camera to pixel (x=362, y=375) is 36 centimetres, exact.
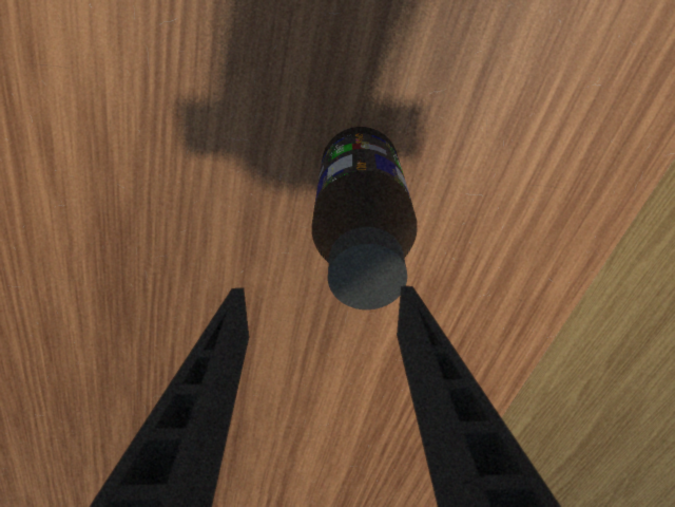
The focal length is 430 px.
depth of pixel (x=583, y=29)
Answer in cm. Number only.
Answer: 22.5
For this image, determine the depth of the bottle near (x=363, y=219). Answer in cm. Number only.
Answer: 16.9
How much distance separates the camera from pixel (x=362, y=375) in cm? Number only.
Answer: 36
